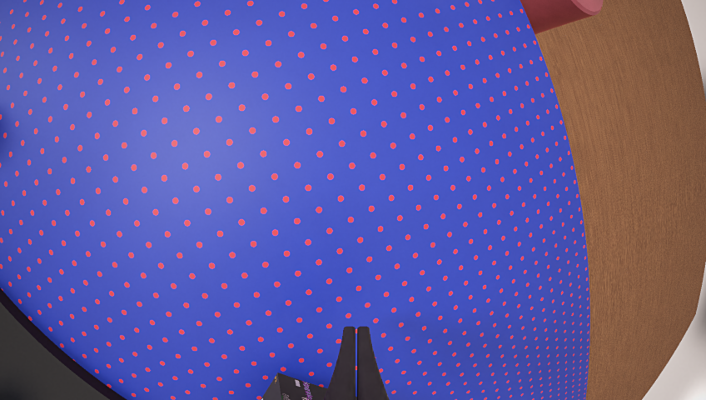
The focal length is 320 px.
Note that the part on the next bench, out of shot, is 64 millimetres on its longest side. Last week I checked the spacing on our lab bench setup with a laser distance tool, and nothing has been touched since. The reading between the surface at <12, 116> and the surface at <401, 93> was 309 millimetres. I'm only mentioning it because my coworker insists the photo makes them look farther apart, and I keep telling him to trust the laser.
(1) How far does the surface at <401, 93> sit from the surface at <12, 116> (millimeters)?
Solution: 309 millimetres
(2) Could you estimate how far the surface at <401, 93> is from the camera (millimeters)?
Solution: 227 millimetres
